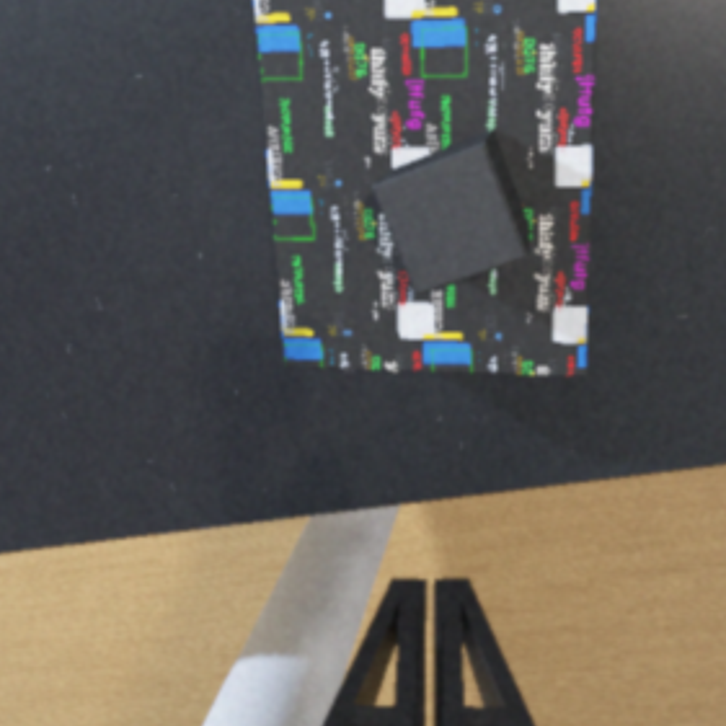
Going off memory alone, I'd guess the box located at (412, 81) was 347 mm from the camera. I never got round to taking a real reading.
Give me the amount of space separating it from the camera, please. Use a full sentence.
The box located at (412, 81) sits 281 mm from the camera.
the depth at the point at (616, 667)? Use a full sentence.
The range from the camera to the point at (616, 667) is 1206 mm.
